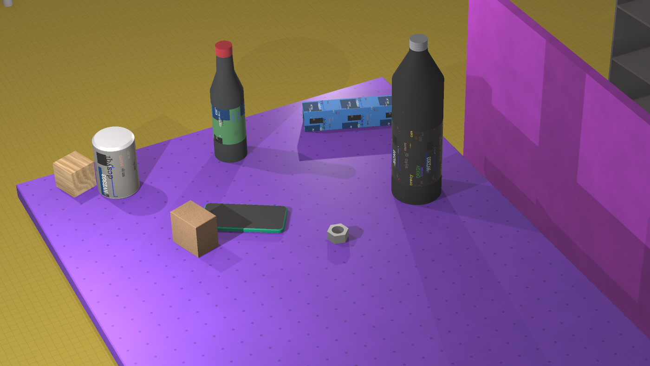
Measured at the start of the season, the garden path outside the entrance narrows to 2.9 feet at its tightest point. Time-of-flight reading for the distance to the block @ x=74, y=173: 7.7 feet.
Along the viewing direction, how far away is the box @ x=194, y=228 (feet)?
7.3 feet
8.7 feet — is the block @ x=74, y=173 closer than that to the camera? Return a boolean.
True
